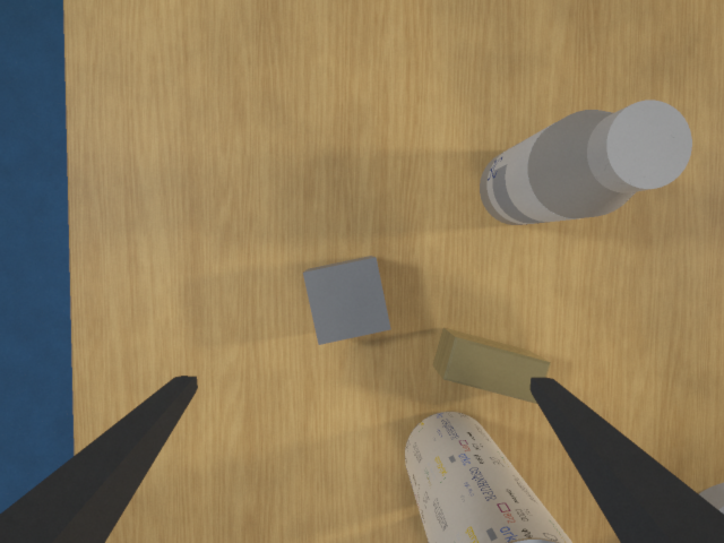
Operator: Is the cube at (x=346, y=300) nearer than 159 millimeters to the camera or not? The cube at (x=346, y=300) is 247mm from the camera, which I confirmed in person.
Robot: no
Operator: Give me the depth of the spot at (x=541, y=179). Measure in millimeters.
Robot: 200 millimeters
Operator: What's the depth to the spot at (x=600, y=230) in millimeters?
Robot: 290 millimeters
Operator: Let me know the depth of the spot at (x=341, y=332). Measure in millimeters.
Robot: 248 millimeters
